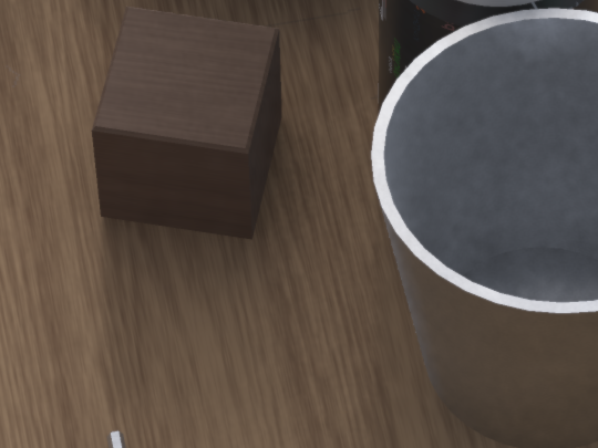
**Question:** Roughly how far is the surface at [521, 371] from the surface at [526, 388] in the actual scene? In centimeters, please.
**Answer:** 1 cm

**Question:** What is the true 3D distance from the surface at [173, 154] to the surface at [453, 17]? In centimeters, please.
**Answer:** 8.6 cm

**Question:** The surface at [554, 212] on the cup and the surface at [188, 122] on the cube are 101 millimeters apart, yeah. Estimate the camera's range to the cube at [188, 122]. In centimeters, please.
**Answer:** 94.6 cm

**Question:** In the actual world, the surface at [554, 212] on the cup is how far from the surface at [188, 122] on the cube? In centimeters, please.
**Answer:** 10.1 cm

